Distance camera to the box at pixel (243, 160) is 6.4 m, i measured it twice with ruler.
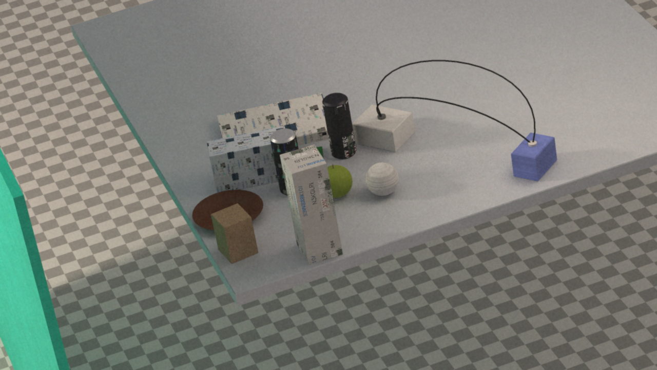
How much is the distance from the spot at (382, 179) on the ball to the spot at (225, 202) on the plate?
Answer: 0.45 m
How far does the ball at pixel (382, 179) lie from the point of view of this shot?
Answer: 6.25 m
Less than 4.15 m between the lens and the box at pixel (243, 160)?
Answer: no
